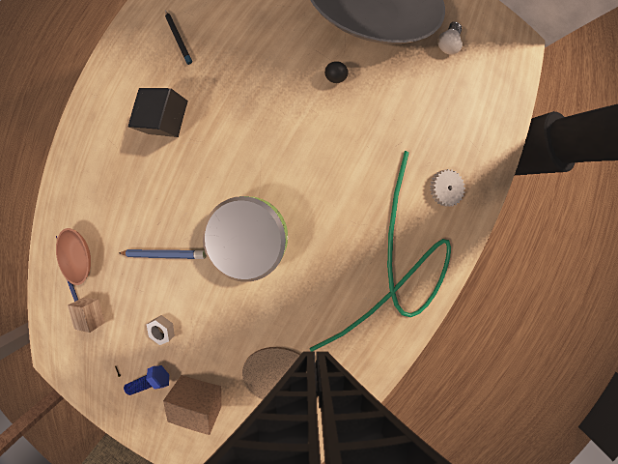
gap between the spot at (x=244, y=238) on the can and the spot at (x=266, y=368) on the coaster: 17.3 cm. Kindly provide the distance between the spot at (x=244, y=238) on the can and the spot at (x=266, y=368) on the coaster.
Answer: 17.3 cm
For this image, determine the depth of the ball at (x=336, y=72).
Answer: approx. 24 cm
